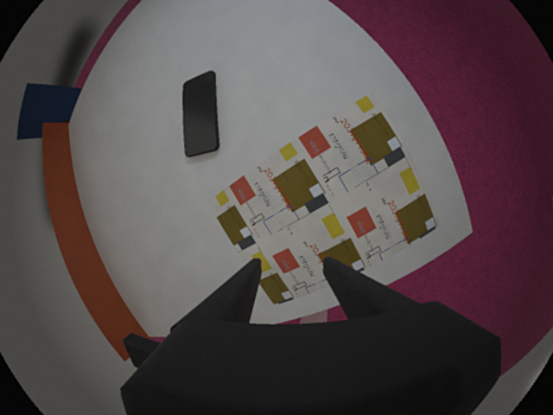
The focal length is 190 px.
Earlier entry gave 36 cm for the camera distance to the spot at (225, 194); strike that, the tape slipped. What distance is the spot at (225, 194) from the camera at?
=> 29.2 cm
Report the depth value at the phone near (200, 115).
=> 27 cm
